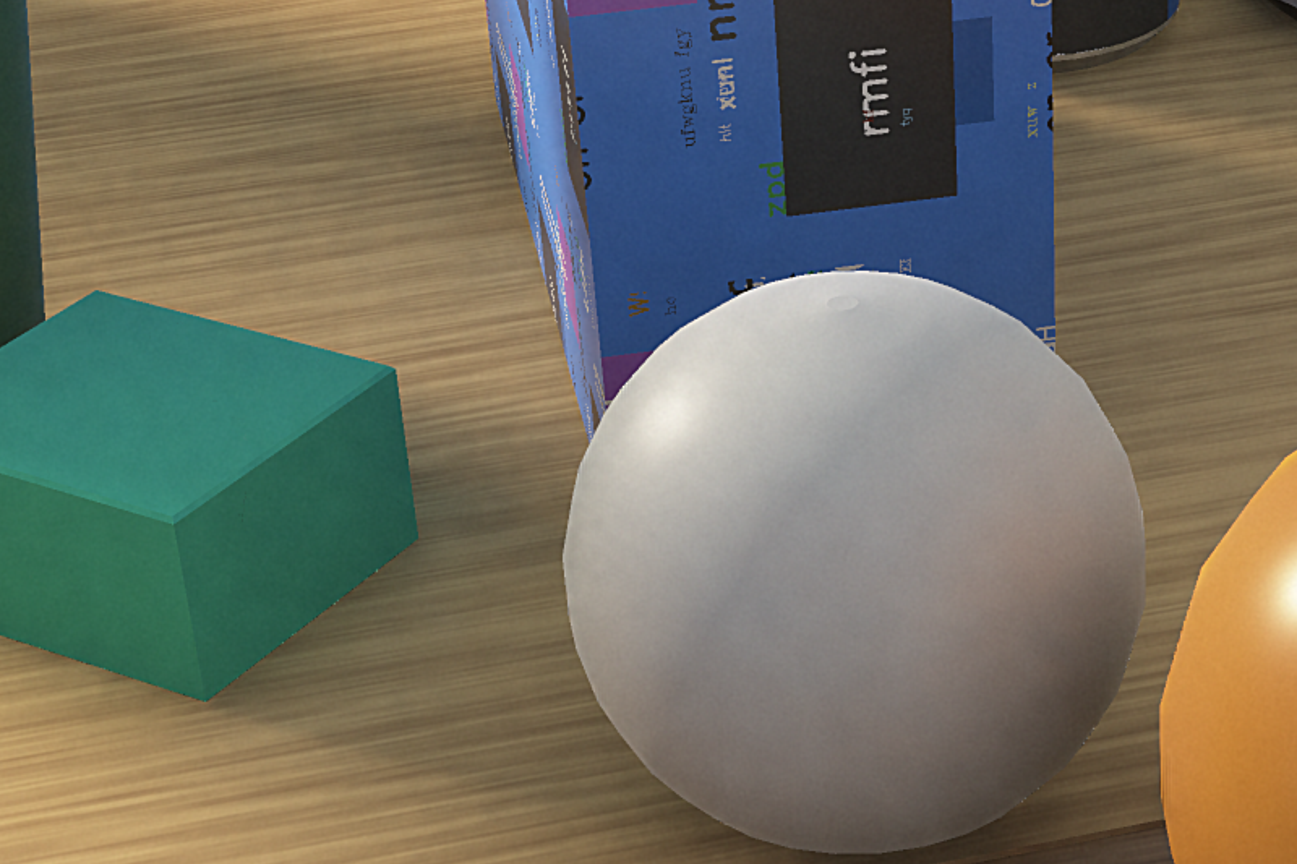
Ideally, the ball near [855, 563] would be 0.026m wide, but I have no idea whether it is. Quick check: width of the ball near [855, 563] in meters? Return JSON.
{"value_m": 0.064}
